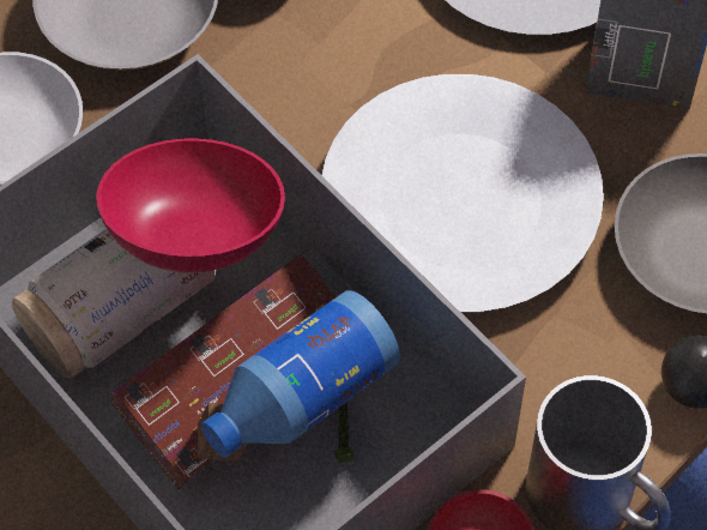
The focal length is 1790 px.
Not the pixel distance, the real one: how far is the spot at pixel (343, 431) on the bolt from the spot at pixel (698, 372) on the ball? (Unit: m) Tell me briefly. I'd say 0.27 m.
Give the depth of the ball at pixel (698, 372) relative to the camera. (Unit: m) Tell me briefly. It's about 1.36 m away.
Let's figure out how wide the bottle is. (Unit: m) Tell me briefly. Just about 0.07 m.
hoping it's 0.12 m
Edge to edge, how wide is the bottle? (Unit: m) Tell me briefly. Just about 0.07 m.
